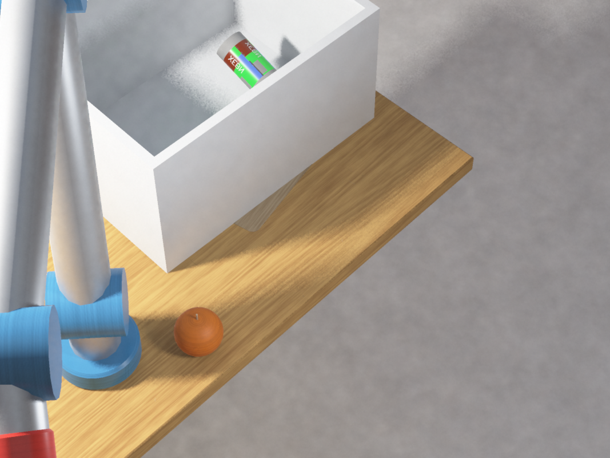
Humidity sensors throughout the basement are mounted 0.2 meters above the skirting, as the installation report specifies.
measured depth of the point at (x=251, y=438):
2.55 meters
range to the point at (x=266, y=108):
1.87 meters
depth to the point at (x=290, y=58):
2.16 meters
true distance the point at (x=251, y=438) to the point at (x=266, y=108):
0.86 meters
